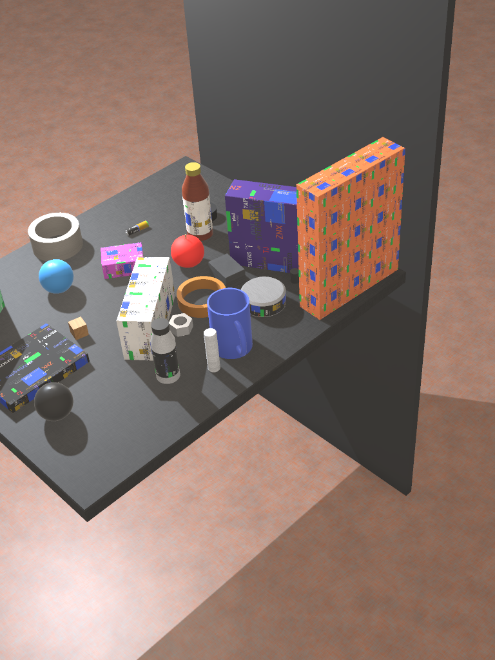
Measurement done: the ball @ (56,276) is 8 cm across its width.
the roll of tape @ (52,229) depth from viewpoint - 249 cm.
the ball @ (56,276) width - 8 cm.
